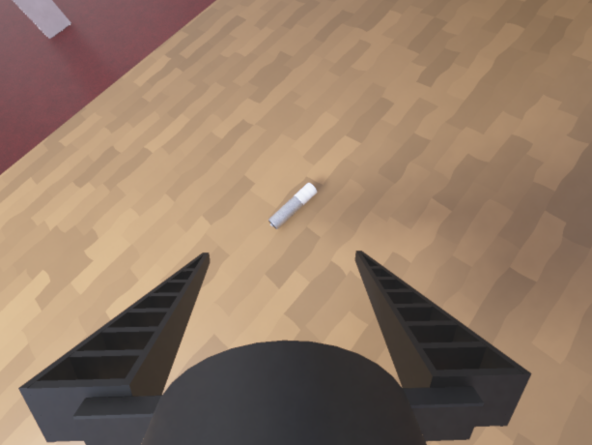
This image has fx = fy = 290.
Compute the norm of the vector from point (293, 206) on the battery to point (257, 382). 173 mm.
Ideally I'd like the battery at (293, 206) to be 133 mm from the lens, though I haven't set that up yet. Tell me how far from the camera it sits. 222 mm.
